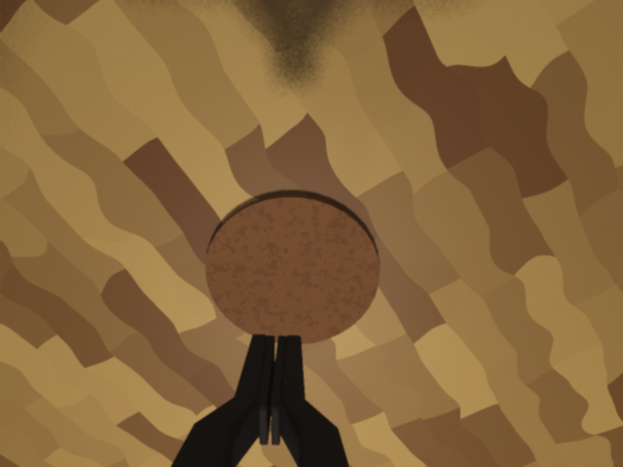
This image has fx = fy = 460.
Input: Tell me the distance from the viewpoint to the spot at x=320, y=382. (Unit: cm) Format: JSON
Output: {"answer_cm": 31.3}
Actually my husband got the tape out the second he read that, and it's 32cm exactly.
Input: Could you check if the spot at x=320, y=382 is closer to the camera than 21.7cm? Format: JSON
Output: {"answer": false}
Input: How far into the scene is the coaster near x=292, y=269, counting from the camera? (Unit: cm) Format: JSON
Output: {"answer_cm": 27.2}
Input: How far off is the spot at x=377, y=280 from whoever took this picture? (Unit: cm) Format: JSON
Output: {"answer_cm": 27.6}
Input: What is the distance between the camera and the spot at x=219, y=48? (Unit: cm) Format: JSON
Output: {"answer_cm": 22}
